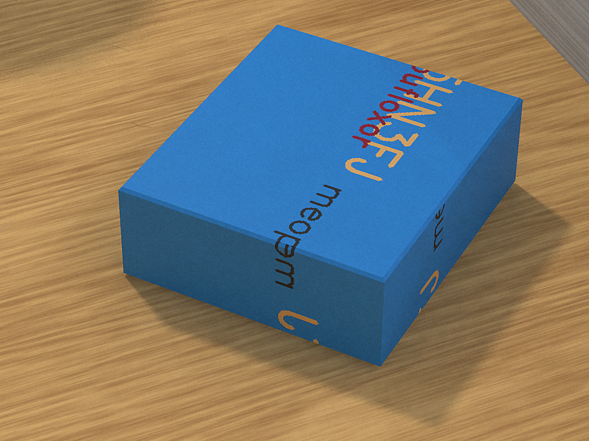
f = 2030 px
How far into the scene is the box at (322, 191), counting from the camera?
505 mm.
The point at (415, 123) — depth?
527 mm.
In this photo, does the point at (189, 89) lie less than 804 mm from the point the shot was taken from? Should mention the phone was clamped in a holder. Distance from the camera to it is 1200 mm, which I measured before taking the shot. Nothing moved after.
No.
